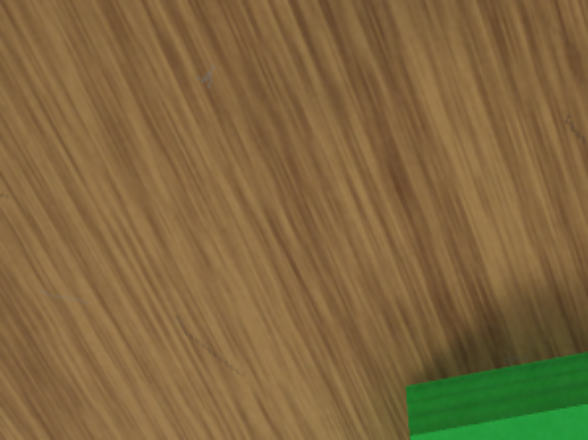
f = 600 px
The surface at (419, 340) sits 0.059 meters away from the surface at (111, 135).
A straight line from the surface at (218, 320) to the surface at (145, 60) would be 0.043 meters long.
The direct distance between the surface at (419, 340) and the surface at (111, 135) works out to 0.059 meters.
